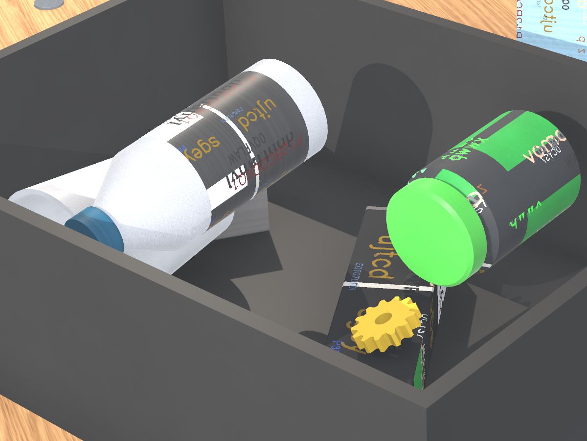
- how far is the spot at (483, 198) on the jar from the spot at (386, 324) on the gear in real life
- 85 millimeters
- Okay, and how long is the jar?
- 109 millimeters
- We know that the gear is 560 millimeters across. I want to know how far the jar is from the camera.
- 923 millimeters
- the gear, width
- Roughly 35 millimeters. The 560 millimeters figure must have the wrong number or unit.
